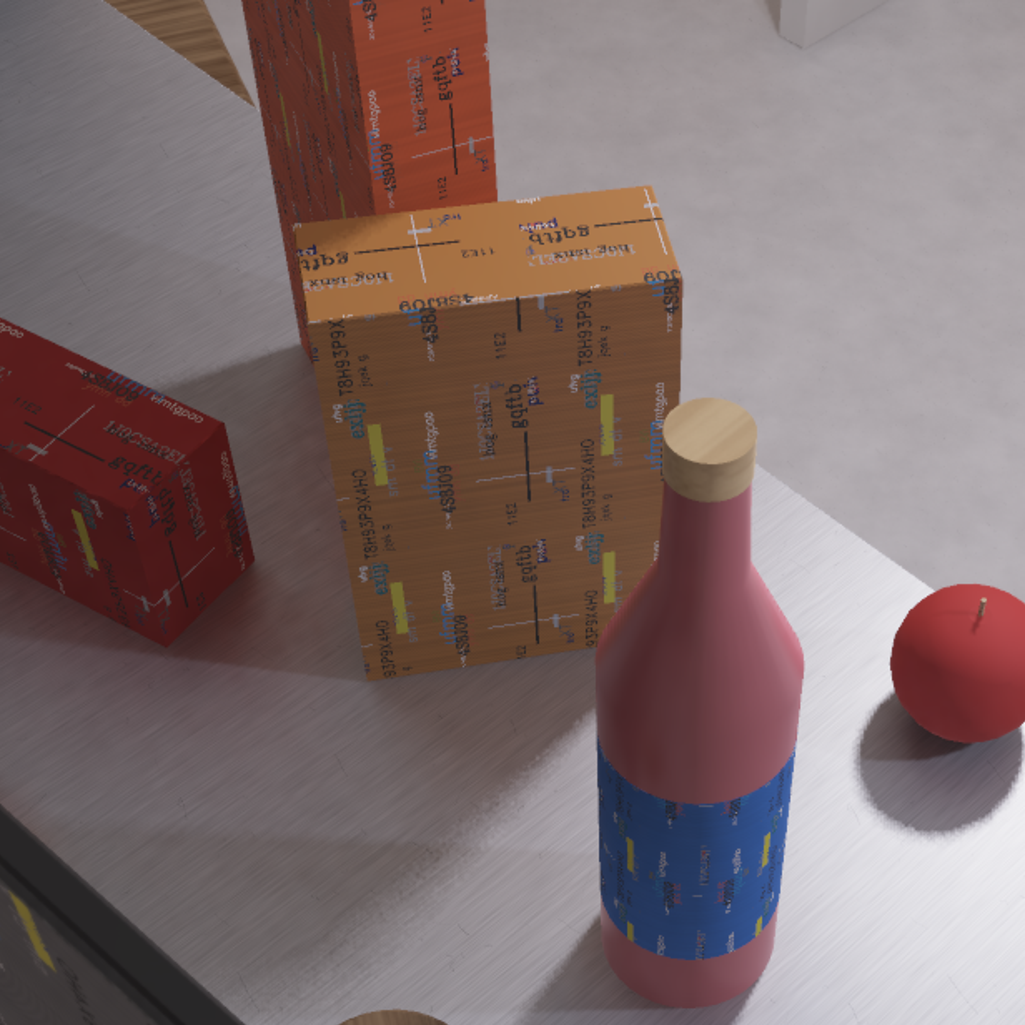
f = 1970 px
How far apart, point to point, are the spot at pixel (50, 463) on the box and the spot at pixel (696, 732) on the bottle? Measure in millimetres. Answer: I'd say 374mm.
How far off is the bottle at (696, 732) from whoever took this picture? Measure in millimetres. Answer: I'd say 688mm.
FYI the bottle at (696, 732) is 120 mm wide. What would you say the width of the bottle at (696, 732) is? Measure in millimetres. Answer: The stated value is 120mm.
